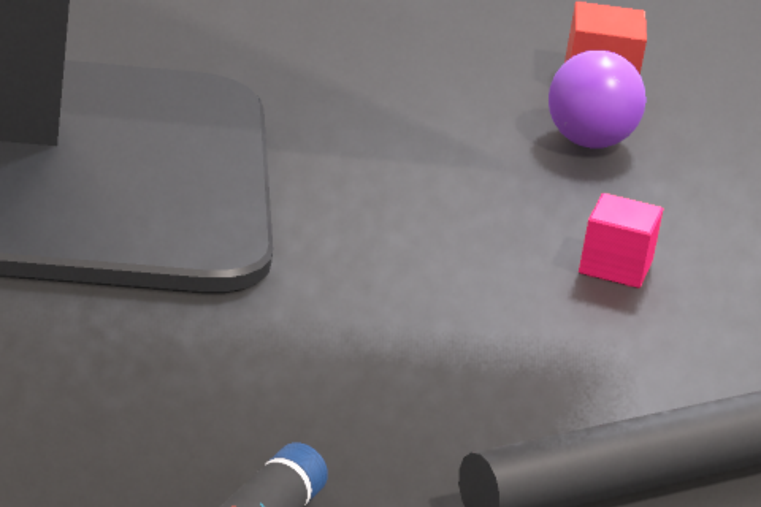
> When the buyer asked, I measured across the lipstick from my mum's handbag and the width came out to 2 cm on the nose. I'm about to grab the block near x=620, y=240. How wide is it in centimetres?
2.6 cm
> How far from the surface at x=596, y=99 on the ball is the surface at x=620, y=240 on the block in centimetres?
10.1 cm
